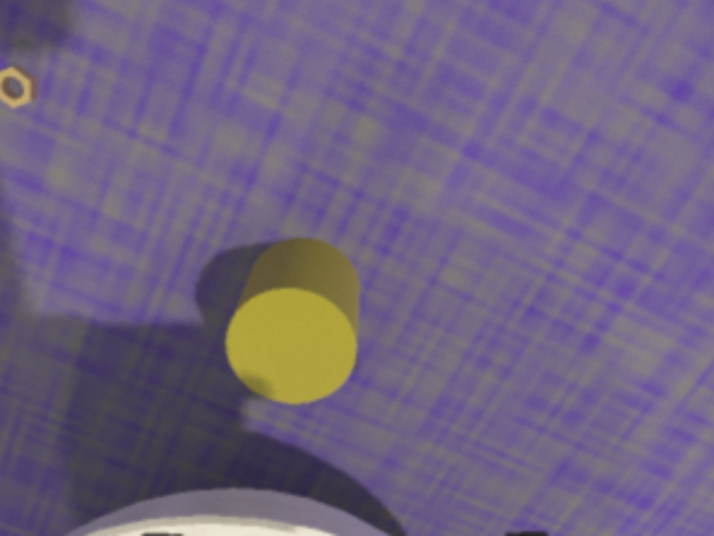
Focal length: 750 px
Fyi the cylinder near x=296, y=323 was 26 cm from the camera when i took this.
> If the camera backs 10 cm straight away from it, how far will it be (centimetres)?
36 cm
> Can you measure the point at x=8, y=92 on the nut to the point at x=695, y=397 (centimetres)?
About 30.3 cm
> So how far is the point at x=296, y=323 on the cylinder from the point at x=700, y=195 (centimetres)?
About 16.5 cm
